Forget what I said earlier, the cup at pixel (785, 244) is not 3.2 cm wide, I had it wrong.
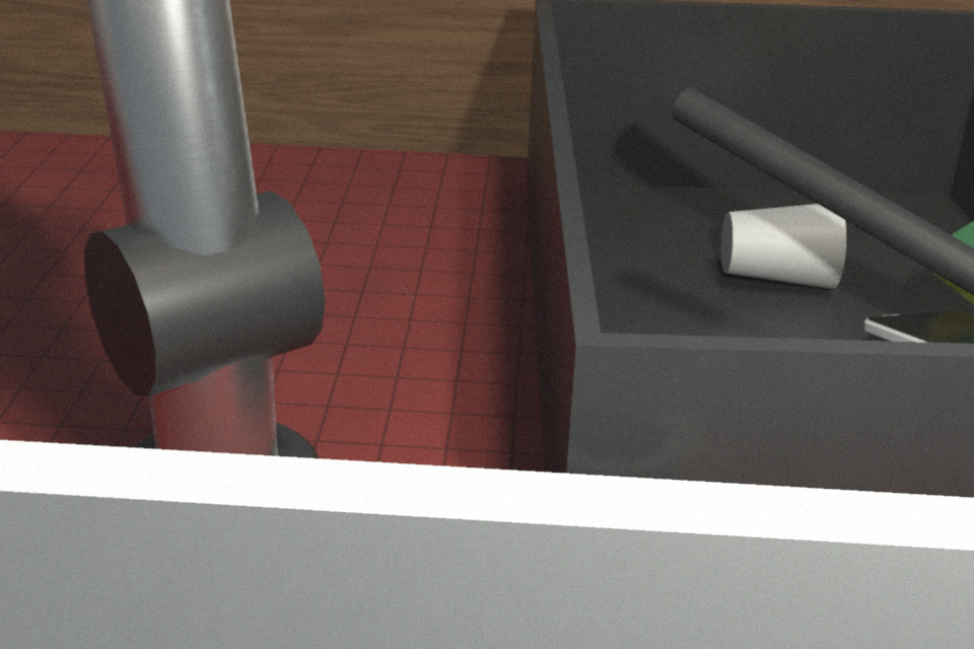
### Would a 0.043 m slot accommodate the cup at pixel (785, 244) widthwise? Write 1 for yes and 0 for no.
0

